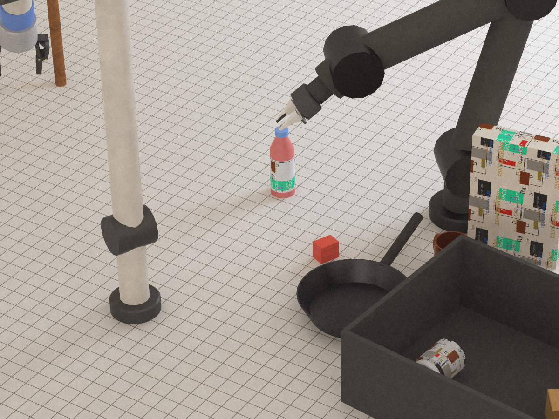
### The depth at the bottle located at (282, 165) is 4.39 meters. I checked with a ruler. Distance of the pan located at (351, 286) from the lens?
4.12 meters.

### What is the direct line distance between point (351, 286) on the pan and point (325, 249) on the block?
It comes to 0.12 meters.

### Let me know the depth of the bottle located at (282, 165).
According to the information above, 4.39 meters.

